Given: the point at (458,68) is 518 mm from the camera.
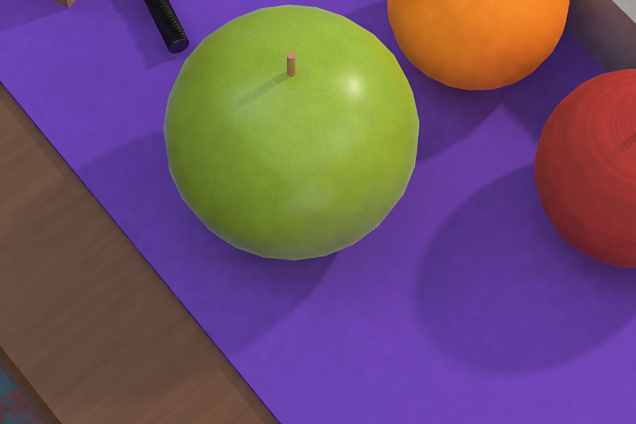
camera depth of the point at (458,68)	518 mm.
